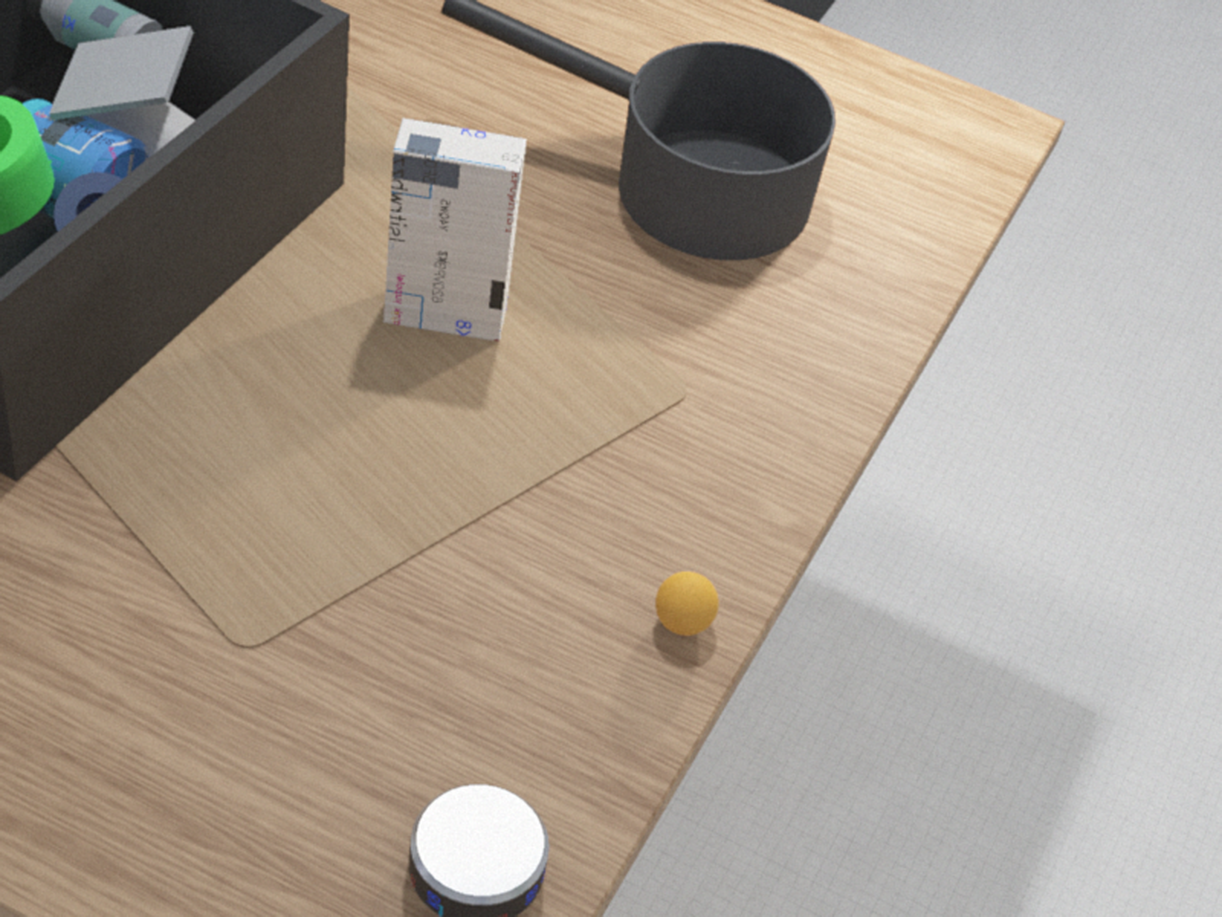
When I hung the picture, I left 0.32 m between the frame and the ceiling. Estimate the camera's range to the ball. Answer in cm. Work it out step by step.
Actual size ≈ 4.3 cm
Opposite edges: (656, 603), (718, 603)
Size in the image = 718 - 656 = 62 px
Focal length ≈ 2070 px
Depth = focal length · actual size / size in the image = 2070 · 4.3 / 62 = 143.6 cm
